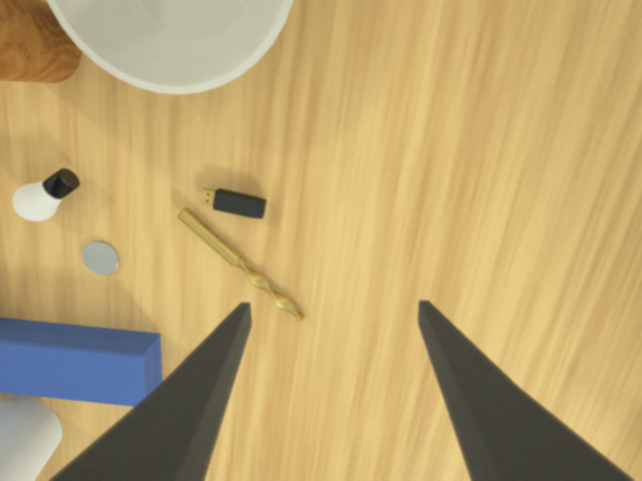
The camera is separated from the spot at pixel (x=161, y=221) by 0.231 meters.
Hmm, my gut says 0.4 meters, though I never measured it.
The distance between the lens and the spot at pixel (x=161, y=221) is 0.231 meters.
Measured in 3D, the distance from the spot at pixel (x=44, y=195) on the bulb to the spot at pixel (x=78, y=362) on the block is 0.091 meters.
